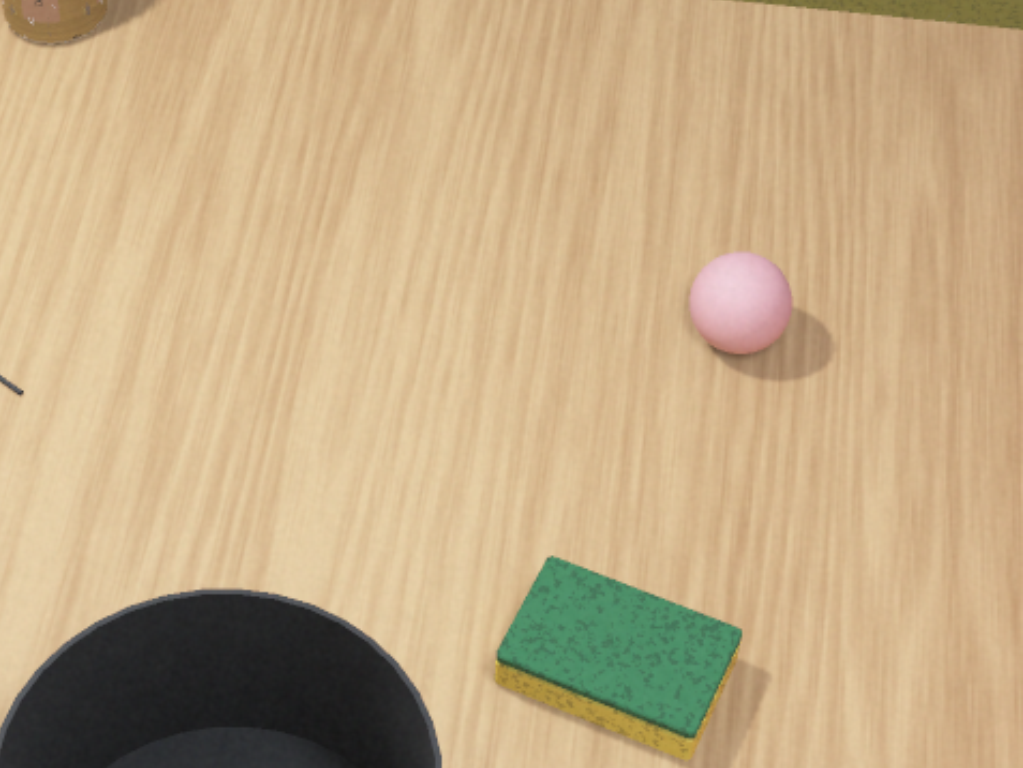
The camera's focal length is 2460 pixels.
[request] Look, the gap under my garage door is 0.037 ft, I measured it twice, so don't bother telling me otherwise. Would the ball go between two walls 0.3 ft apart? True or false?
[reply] True.
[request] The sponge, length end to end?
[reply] 0.3 ft.
